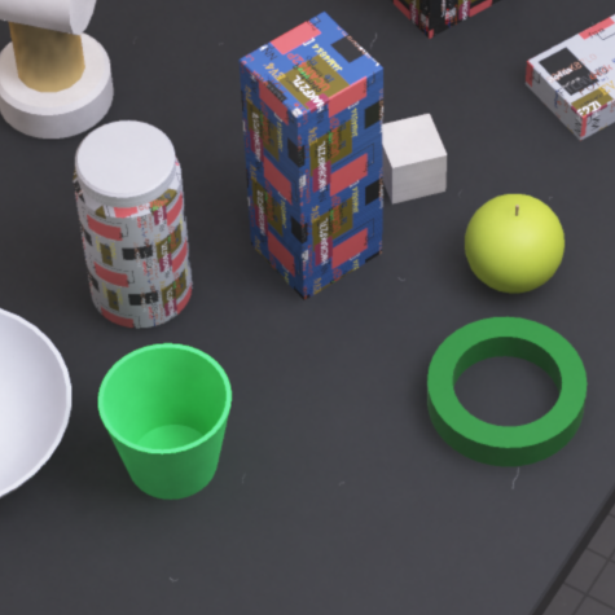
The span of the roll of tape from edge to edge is 0.11 m.
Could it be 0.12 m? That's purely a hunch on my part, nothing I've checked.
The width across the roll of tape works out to 0.11 m.
